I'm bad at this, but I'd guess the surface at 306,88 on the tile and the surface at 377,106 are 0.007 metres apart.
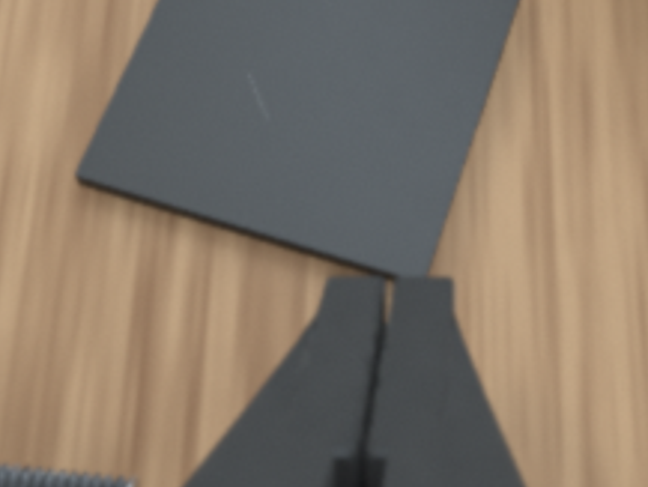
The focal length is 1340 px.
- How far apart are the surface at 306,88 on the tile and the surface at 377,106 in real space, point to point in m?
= 0.01
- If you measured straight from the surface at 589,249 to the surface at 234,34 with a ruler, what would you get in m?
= 0.055
